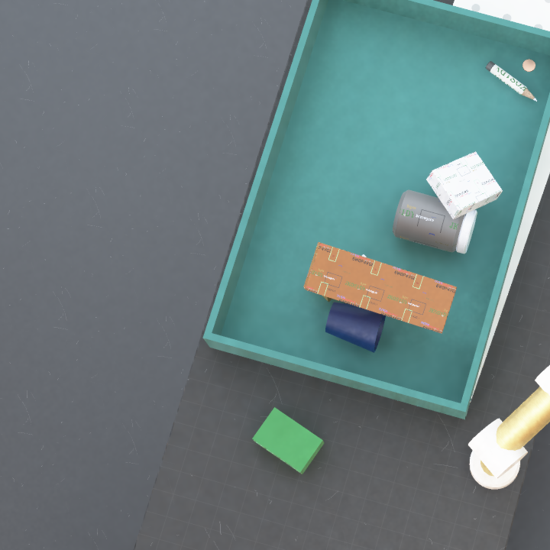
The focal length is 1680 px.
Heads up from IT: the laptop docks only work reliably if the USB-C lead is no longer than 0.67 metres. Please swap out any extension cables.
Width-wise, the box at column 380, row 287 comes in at 0.07 metres.
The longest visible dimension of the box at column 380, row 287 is 0.21 metres.
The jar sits 2.49 metres from the camera.
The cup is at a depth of 2.47 metres.
